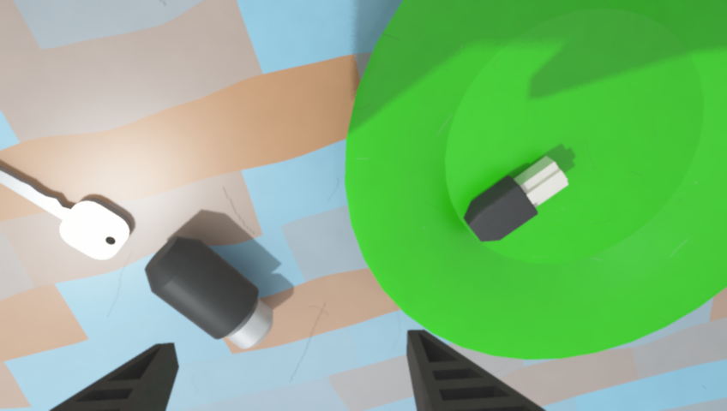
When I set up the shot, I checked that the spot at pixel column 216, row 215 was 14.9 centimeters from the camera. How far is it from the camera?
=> The depth is 14.9 centimeters.
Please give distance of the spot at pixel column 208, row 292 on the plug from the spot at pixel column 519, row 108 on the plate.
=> Straight line: 10.6 centimeters.
